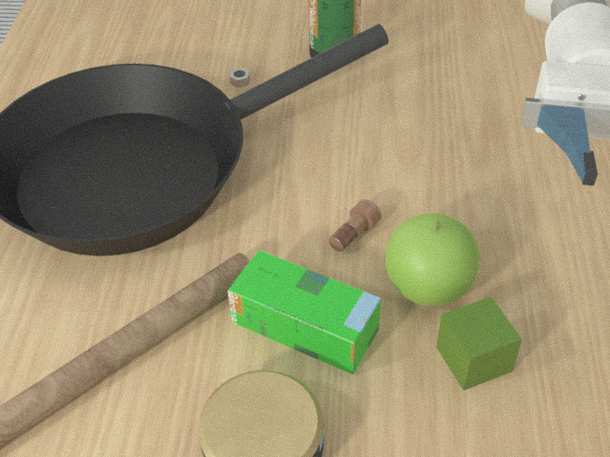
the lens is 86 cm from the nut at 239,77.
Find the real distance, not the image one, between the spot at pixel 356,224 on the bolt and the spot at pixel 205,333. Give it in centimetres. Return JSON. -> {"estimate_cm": 15.6}
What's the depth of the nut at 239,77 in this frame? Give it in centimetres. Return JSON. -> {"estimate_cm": 86}
